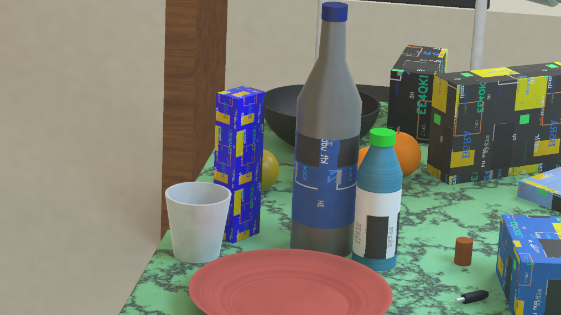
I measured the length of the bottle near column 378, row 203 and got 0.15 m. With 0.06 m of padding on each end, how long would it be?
0.27 m

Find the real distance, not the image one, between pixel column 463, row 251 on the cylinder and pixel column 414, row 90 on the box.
0.41 m

